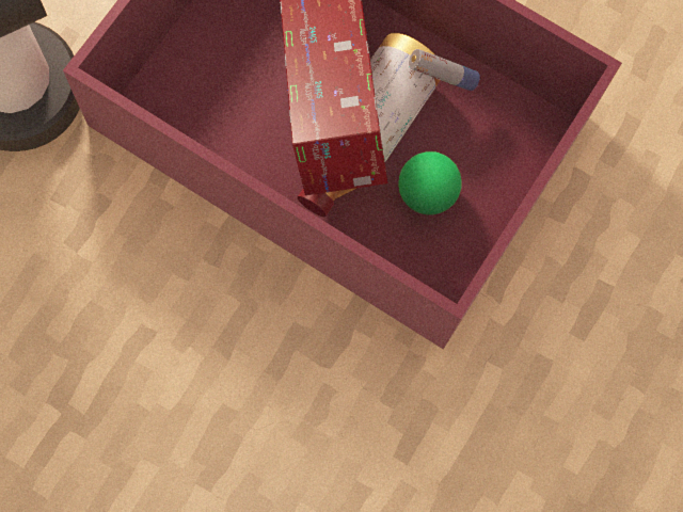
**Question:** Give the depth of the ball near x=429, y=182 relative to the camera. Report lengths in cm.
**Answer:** 103.7

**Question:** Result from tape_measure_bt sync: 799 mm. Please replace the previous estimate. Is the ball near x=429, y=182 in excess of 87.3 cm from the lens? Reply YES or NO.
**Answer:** NO

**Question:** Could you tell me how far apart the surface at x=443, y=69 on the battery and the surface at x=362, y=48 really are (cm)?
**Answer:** 6.9

